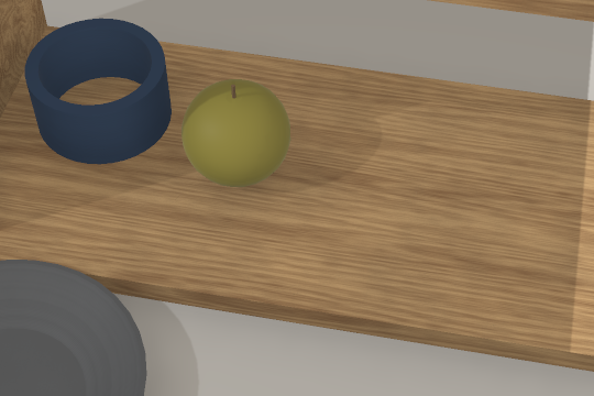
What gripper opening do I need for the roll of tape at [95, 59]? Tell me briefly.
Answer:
Probably around 90 millimetres.
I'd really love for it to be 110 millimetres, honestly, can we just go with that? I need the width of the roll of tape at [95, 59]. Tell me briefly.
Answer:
90 millimetres or so.
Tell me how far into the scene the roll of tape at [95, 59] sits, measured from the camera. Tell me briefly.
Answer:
The roll of tape at [95, 59] sits about 795 millimetres away.
